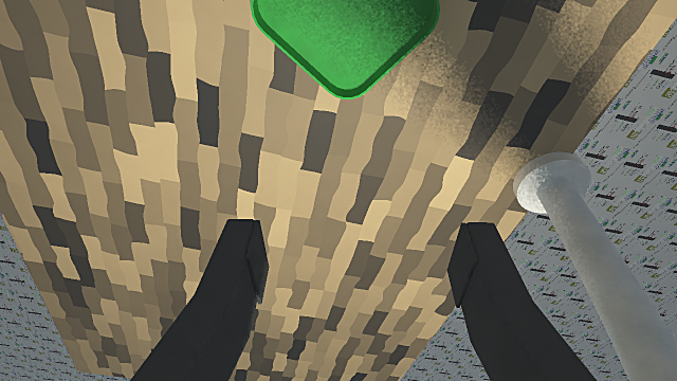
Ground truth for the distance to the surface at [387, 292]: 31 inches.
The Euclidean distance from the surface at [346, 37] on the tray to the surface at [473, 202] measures 13.4 inches.
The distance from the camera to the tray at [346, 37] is 17.9 inches.
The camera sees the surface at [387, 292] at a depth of 31 inches.
